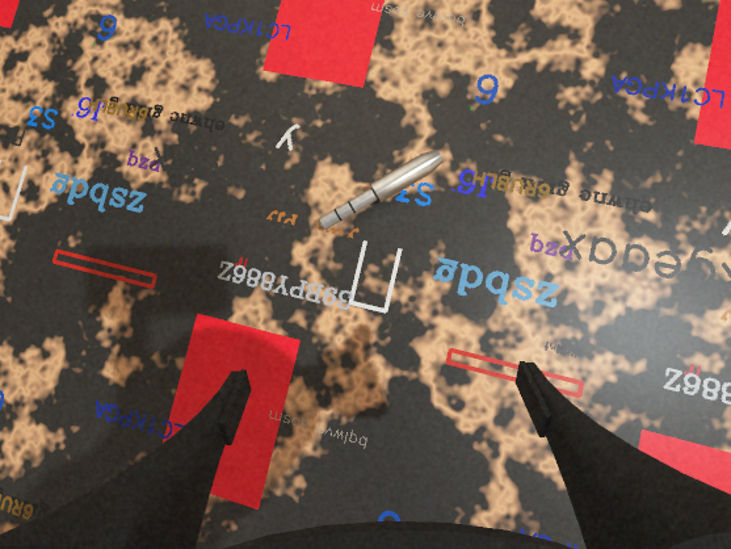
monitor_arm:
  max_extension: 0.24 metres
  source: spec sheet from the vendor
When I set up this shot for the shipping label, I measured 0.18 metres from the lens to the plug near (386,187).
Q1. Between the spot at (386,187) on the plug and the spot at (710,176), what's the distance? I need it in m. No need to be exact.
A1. 0.15

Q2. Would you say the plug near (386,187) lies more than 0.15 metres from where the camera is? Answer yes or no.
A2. yes

